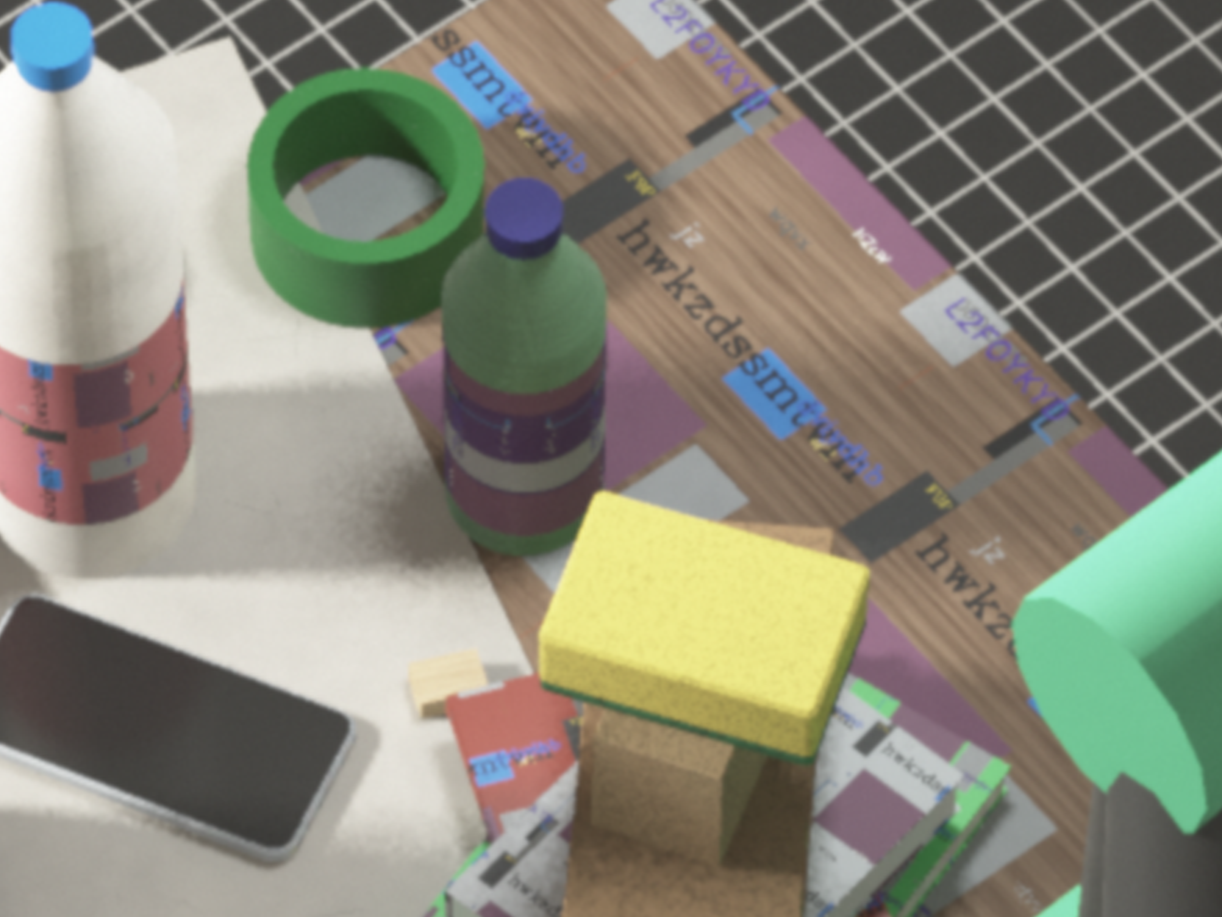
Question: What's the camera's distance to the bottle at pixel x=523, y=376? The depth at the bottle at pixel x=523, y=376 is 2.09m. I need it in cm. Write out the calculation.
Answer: Depth = 209.0 cm (as stated)
So the depth is 209.0 cm.
